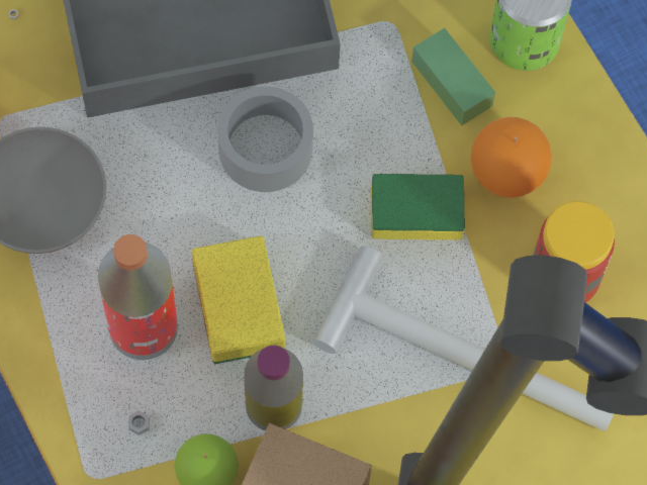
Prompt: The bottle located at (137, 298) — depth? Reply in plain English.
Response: It's about 2.05 metres away.

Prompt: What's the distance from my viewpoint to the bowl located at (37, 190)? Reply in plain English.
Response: Roughly 2.25 metres from the viewpoint.

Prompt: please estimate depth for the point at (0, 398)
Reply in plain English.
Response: Looks like 3 metres.

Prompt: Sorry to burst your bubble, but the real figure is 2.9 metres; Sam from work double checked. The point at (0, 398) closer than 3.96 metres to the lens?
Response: yes

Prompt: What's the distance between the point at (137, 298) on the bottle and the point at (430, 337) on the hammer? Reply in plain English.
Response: 0.3 metres

